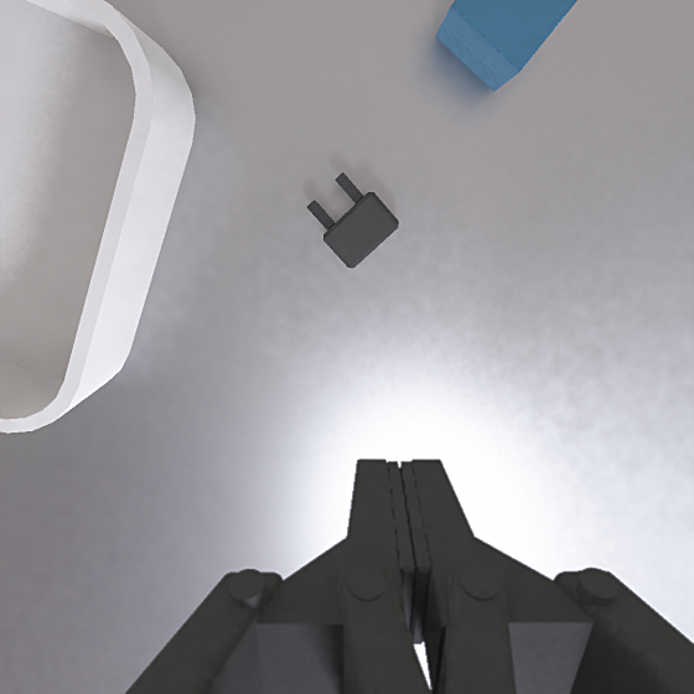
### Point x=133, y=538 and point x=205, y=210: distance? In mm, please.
237 mm

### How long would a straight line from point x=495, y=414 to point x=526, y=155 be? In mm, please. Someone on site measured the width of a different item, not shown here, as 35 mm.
160 mm

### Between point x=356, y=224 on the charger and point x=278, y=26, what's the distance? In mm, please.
112 mm

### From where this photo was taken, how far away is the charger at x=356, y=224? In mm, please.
281 mm

